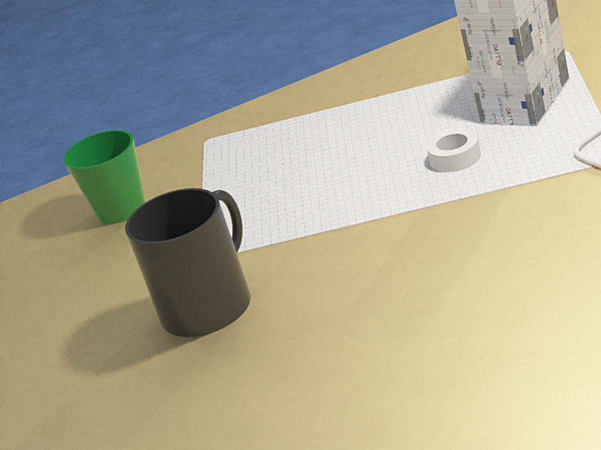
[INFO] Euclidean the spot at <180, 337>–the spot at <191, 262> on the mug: 0.08 metres.
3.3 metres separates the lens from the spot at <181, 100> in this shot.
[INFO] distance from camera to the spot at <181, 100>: 3.3 metres.
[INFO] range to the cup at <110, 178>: 1.43 metres.
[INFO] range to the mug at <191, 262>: 1.22 metres.
